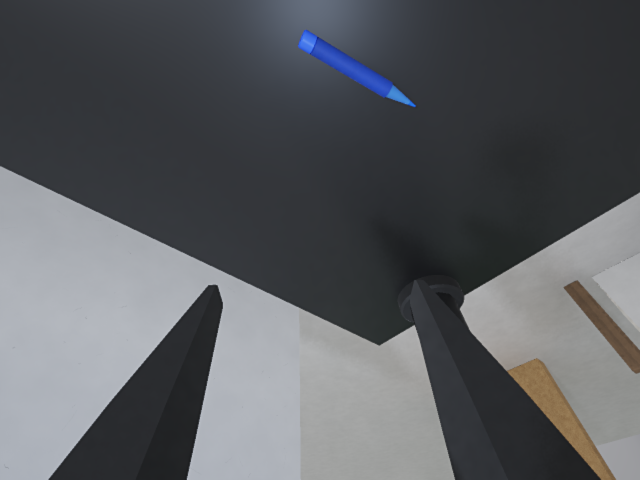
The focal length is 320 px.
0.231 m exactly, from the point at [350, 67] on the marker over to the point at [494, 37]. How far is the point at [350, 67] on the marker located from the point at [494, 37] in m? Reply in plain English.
From the point at [350, 67] on the marker to the point at [494, 37] it is 0.231 m.
